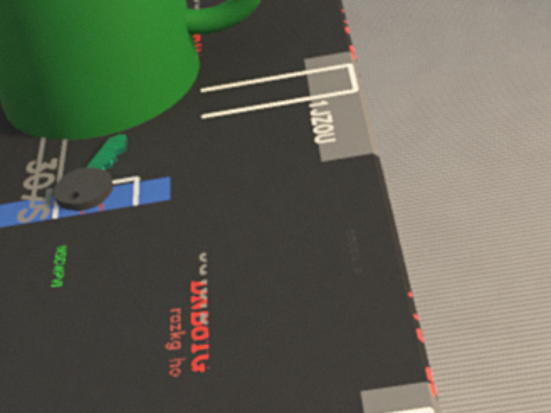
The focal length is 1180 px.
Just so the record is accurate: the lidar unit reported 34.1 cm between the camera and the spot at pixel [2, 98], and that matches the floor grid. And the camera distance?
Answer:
34.1 cm
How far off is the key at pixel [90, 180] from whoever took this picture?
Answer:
roughly 31.2 cm
